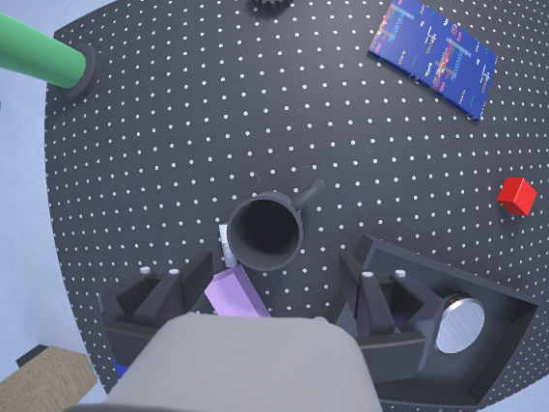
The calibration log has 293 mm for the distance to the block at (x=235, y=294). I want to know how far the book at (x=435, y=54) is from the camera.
Approx. 275 mm.

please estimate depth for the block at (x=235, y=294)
293 mm.

